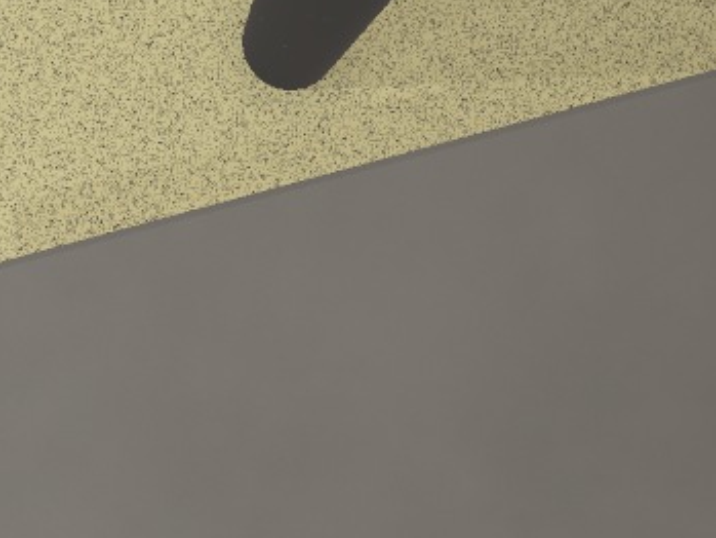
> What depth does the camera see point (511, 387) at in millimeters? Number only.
283
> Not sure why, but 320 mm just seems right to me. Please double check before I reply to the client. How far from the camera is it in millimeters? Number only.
283
